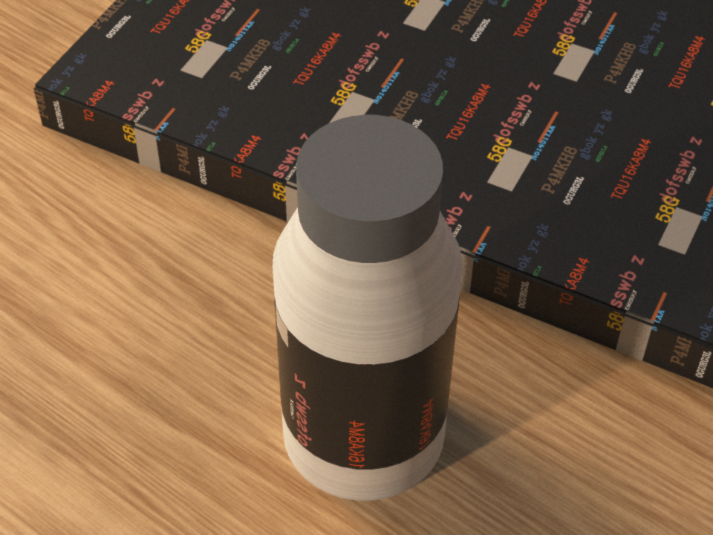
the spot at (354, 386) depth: 303 mm
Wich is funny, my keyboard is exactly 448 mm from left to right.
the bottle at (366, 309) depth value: 285 mm
